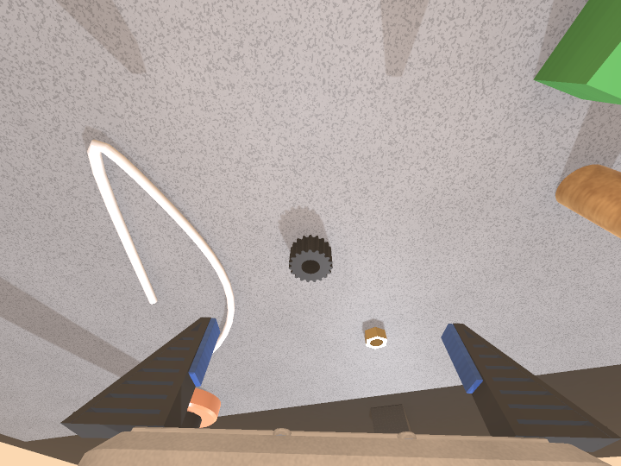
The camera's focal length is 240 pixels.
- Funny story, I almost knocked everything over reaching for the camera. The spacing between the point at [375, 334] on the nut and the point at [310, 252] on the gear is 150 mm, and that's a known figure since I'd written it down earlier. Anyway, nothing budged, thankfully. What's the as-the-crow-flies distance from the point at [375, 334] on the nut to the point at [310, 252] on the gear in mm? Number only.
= 150
